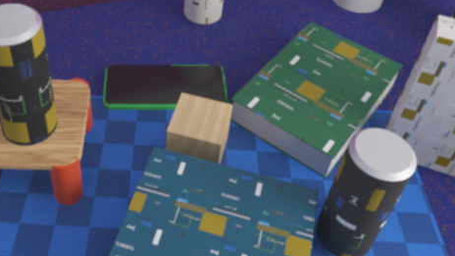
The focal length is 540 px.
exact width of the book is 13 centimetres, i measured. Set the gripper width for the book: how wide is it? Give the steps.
Physical size ≈ 13.0 cm, as given
There's nothing to calculate: the width is 13.0 cm.
